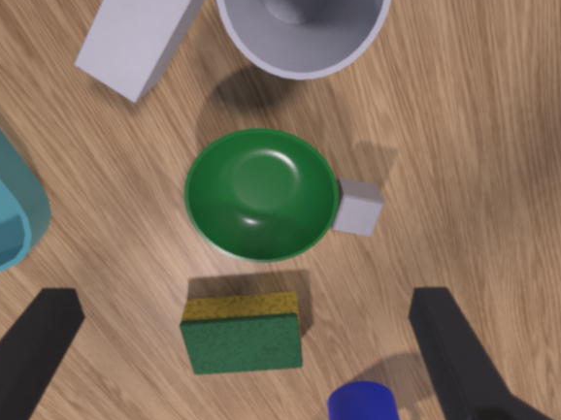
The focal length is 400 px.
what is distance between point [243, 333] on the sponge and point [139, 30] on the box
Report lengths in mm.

255 millimeters.

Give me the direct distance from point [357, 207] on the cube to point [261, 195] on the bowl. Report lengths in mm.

77 millimeters.

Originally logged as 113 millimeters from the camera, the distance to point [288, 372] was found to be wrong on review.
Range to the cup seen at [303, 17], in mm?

258 millimeters.

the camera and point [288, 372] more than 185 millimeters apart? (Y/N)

Y.

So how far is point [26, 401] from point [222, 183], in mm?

234 millimeters.

